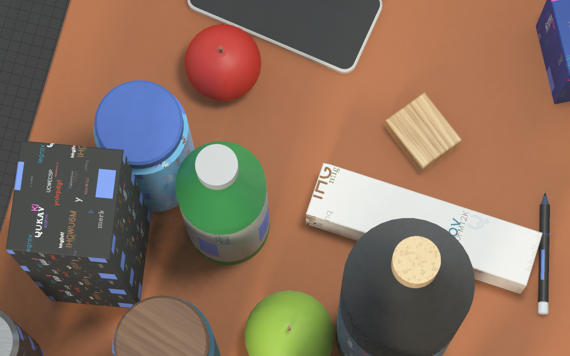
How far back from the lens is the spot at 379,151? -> In camera coordinates, the spot at 379,151 has a depth of 1357 mm.
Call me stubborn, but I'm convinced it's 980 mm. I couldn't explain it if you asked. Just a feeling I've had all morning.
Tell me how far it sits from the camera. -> The camera is separated from the spot at 379,151 by 1357 mm.
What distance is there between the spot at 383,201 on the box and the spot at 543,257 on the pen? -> The spot at 383,201 on the box and the spot at 543,257 on the pen are 139 mm apart.
